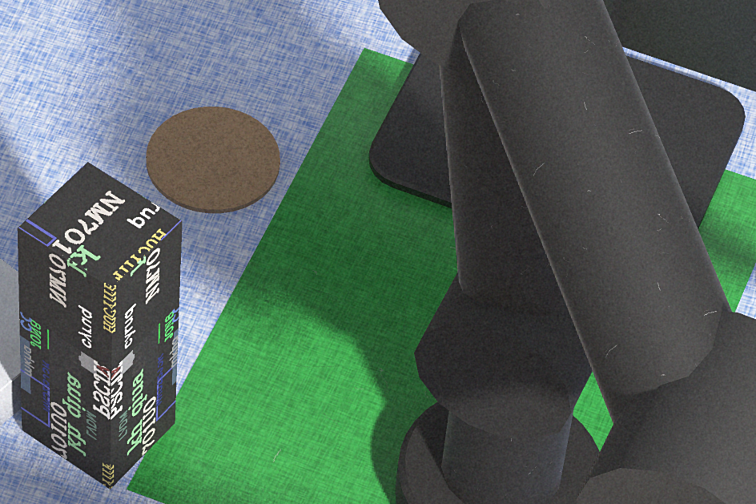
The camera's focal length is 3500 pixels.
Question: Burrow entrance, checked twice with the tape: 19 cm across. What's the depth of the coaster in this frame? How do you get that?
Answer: Actual span: about 8.8 cm
Edge pixels: (146, 159), (279, 159)
Apparent span = 279 - 146 = 133 px
Depth = focal length * actual span / apparent span = 3500 * 8.8 / 133 = 231.6 cm
